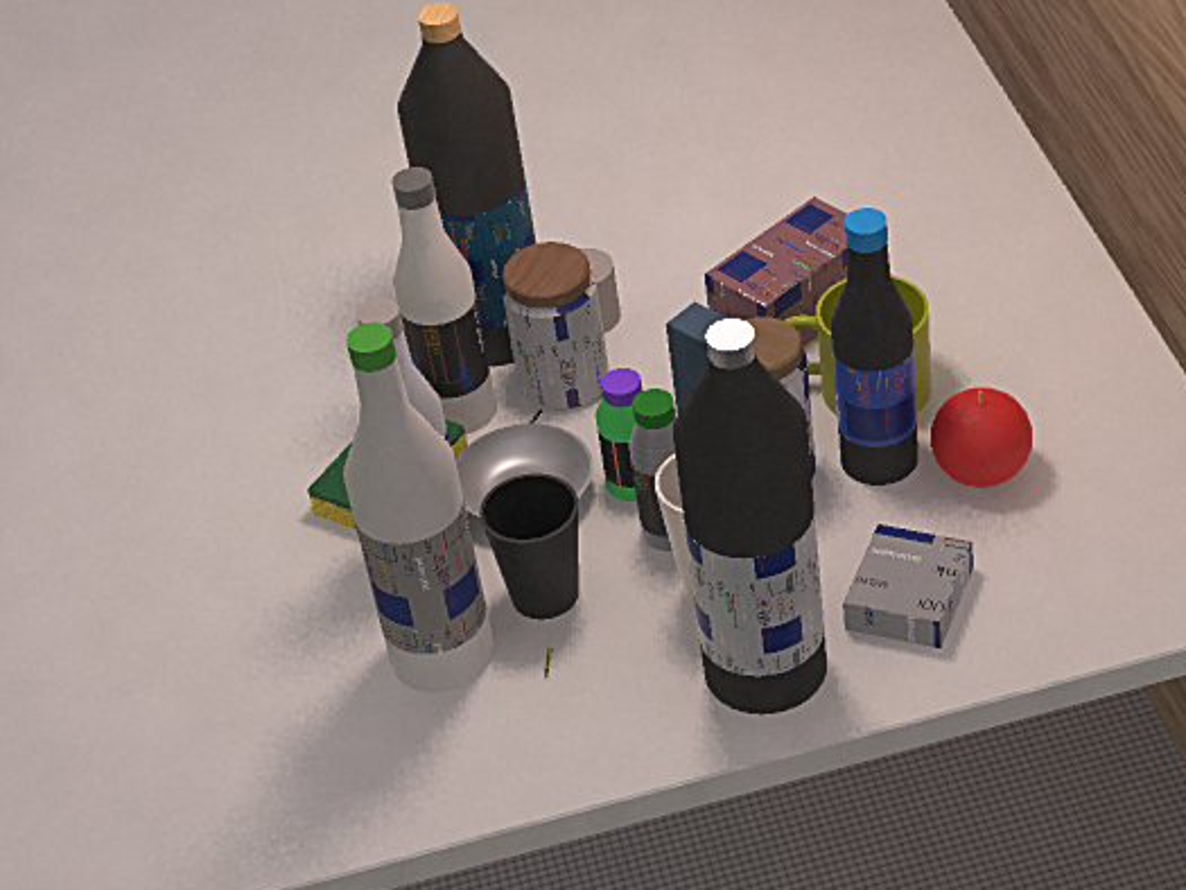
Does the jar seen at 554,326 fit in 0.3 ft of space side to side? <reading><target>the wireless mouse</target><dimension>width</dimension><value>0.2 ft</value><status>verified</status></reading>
yes

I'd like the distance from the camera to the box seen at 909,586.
6 ft

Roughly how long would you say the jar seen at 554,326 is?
0.4 ft

